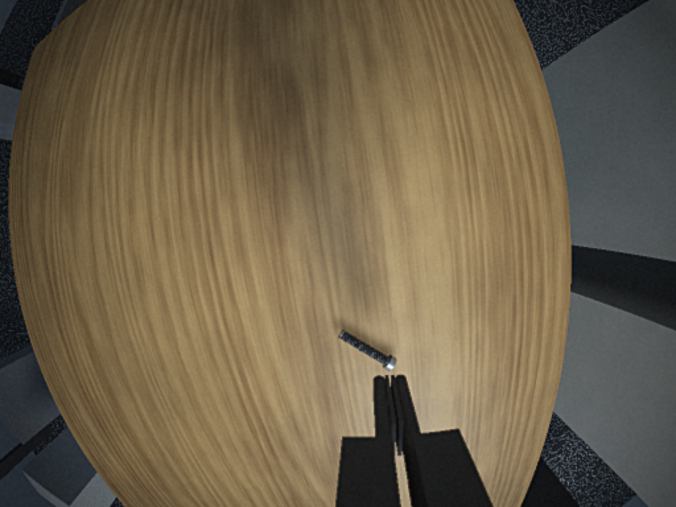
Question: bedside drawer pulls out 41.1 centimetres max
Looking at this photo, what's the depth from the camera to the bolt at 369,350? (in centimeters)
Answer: 15.4 centimetres.

